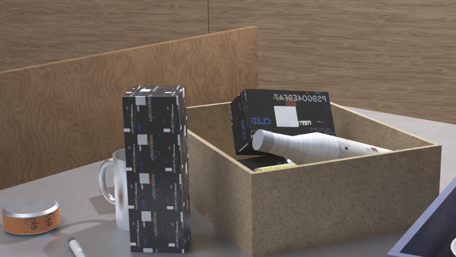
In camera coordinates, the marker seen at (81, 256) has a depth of 112.3 cm.
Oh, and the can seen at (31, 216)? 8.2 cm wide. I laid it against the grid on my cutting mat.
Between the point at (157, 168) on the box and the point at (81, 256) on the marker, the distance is 15.6 cm.
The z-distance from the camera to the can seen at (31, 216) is 121.3 cm.
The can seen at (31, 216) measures 8.2 cm across.
